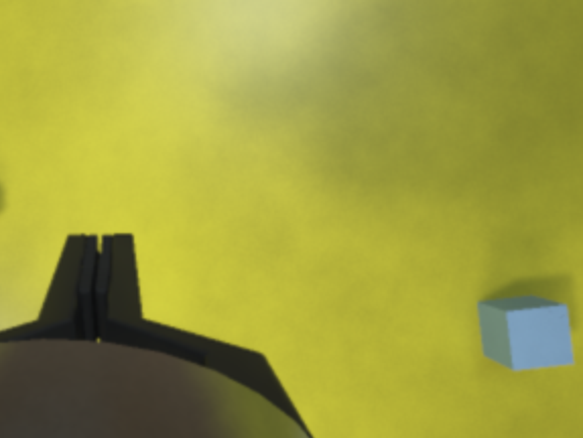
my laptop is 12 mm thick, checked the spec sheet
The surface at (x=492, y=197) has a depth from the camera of 243 mm.
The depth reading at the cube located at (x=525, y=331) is 225 mm.
